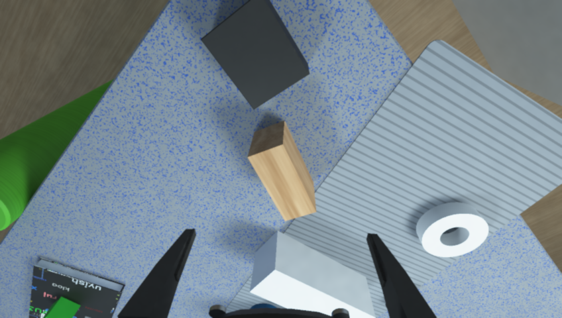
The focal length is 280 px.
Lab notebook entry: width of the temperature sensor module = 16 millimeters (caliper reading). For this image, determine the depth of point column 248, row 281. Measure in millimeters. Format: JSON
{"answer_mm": 416}
